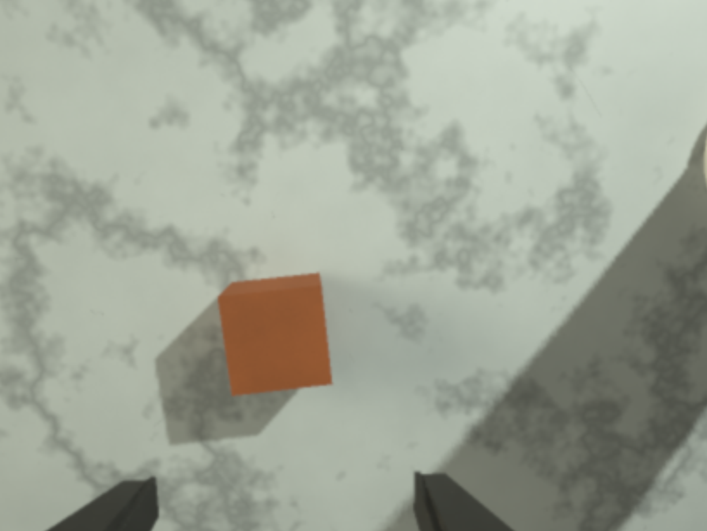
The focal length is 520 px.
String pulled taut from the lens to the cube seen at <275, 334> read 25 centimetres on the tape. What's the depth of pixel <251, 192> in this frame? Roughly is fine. 29 centimetres
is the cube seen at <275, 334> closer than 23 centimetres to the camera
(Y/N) N
